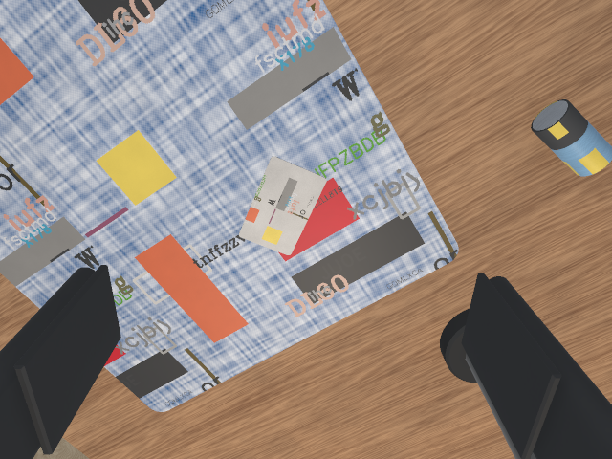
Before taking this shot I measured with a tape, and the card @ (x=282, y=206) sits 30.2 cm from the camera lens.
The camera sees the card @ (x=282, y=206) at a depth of 30.2 cm.
